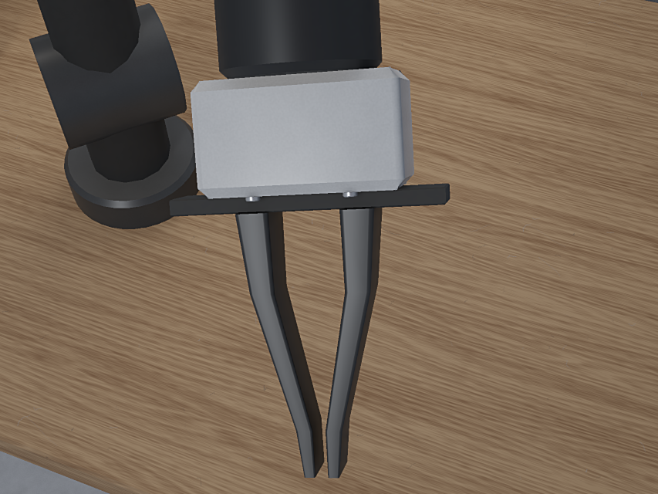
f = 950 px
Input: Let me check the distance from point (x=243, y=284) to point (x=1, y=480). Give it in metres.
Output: Roughly 0.754m
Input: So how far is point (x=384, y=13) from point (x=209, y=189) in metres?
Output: Roughly 0.627m
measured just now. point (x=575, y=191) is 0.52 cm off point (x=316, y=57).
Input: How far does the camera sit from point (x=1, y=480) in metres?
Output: Roughly 1.312m
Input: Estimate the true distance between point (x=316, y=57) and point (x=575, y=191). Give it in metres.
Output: That 0.52 cm doesn't fit this picture. I'd estimate 0.517m.
